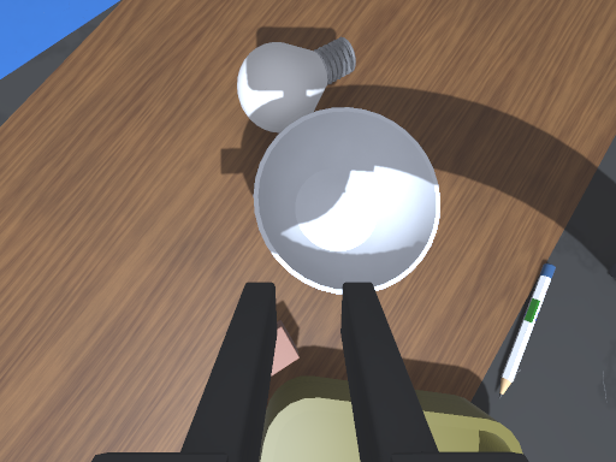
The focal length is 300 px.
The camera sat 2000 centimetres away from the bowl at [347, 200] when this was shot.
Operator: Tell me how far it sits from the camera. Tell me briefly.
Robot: 2000 centimetres can't be right. It looks like about 23.9 centimetres.
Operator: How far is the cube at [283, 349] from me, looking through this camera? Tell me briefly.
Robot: The cube at [283, 349] sits about 20.1 centimetres away.
